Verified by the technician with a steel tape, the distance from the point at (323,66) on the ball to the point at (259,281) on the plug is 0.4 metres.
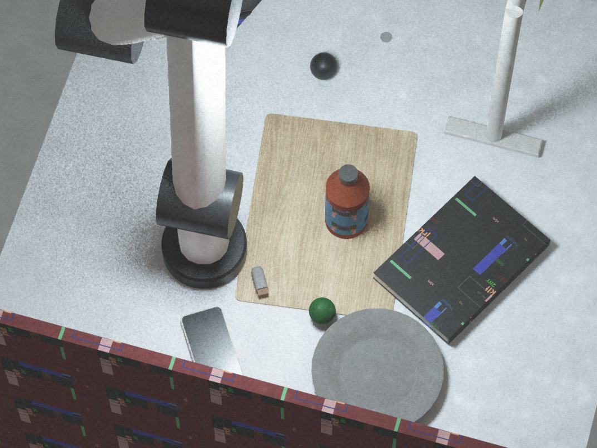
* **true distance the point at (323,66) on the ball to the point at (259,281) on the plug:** 0.4 metres
